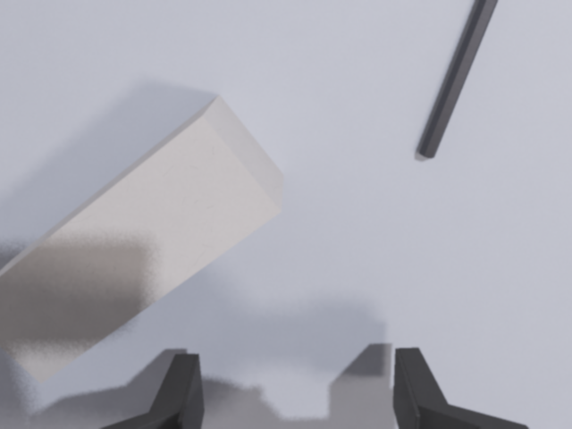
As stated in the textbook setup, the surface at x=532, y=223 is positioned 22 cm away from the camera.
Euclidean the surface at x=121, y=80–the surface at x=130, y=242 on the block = 6 cm
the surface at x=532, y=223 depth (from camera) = 22 cm
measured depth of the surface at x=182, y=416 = 19 cm
